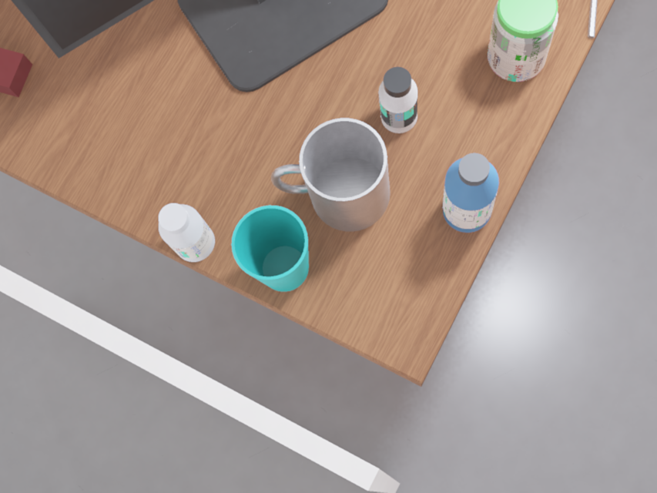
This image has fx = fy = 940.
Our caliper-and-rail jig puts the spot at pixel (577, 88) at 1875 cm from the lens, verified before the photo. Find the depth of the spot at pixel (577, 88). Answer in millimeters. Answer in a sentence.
About 1875 millimetres, going by the photo. Is 1875 cm a typo?

